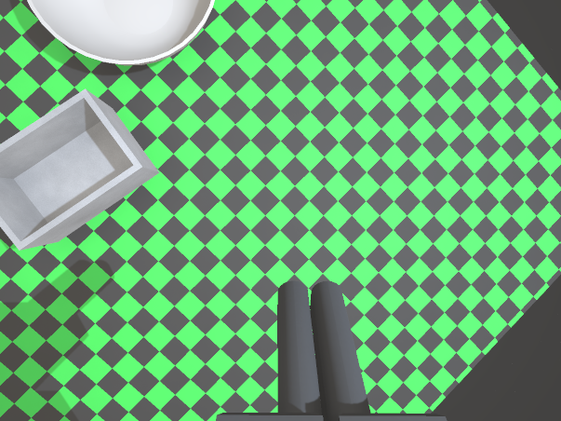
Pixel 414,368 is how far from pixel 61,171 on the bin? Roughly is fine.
Taking depth into account, pixel 61,171 on the bin and pixel 414,368 are 41 cm apart.
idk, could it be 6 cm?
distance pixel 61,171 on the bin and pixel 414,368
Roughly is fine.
From pixel 61,171 on the bin to pixel 414,368 it is 41 cm.
